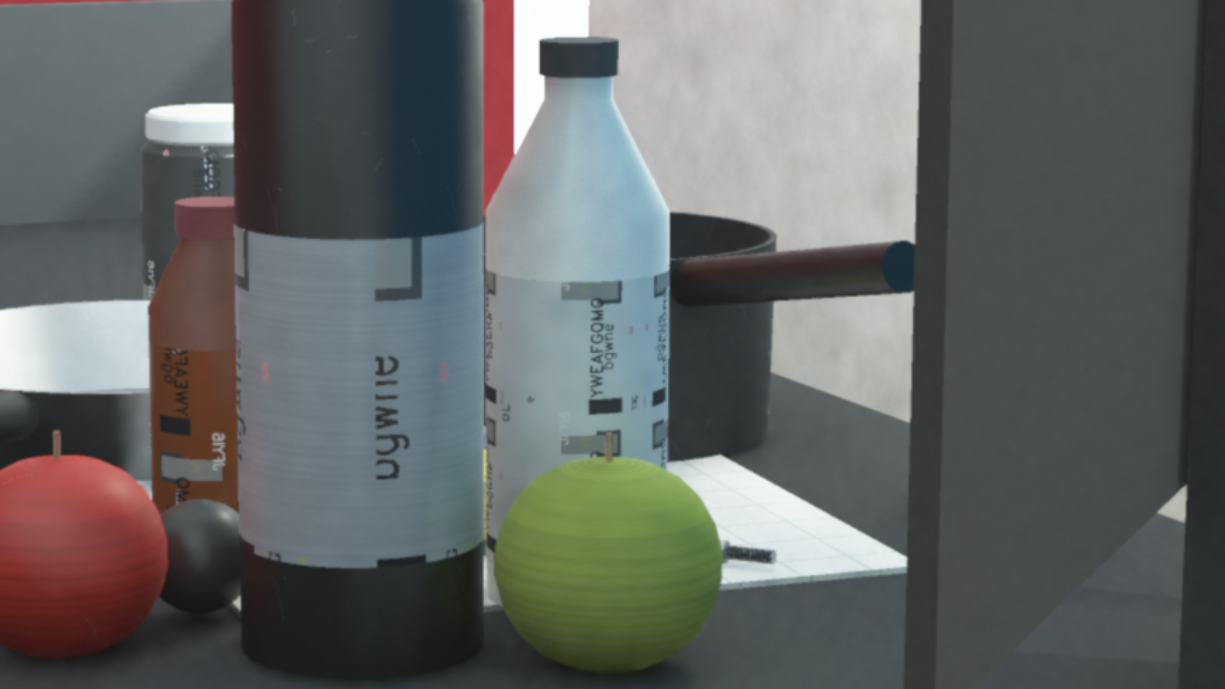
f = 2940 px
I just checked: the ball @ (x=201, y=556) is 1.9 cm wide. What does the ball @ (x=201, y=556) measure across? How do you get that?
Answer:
Physical size: about 1.9 cm (your figure)
So the width is 1.9 cm.
